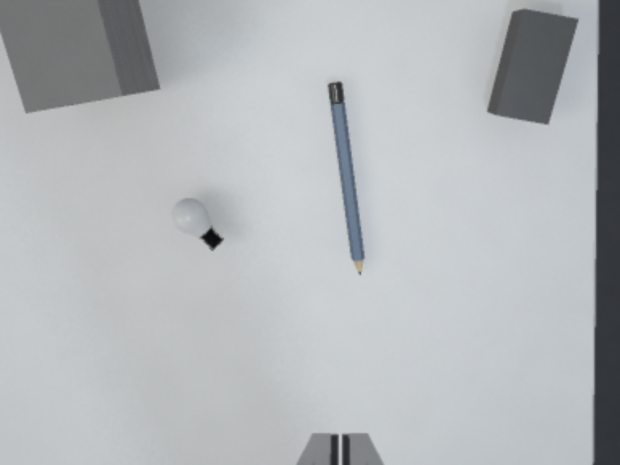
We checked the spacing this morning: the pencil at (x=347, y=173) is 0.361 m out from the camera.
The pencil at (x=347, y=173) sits 0.361 m from the camera.
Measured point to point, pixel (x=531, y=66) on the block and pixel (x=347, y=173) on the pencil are 0.124 m apart.
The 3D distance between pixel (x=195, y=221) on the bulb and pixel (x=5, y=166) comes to 0.136 m.
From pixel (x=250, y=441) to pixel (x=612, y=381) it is 0.932 m.
